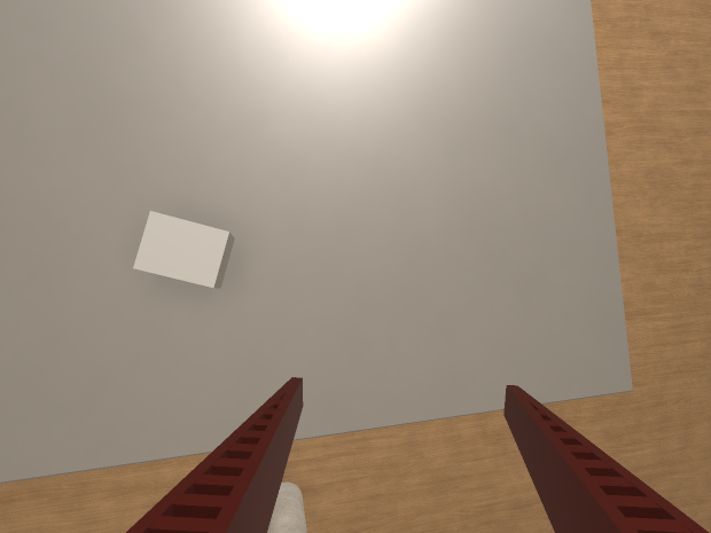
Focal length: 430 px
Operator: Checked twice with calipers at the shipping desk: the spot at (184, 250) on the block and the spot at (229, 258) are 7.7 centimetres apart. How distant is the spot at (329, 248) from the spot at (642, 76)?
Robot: ~179.2 centimetres
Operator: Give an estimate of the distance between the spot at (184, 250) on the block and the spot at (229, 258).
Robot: 7.7 centimetres
